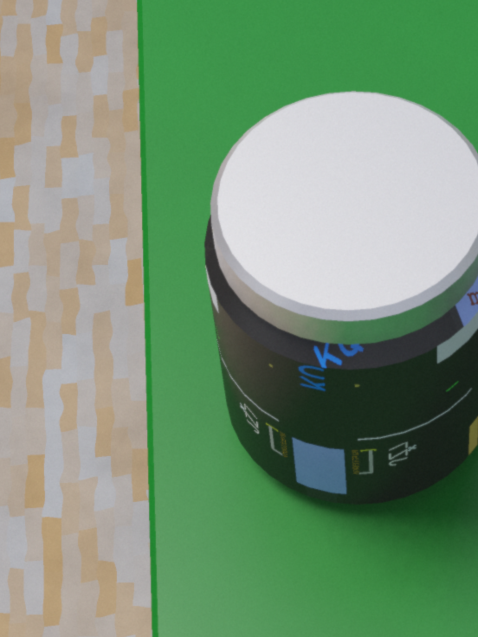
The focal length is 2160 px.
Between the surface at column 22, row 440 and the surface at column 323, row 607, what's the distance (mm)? Straight line: 992 millimetres.
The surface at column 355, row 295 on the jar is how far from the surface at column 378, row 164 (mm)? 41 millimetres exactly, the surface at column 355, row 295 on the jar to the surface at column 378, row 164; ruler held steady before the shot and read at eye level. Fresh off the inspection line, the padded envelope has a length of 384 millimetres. Based on your figure, 41 millimetres.
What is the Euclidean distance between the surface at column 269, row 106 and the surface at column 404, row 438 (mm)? Straight line: 157 millimetres.
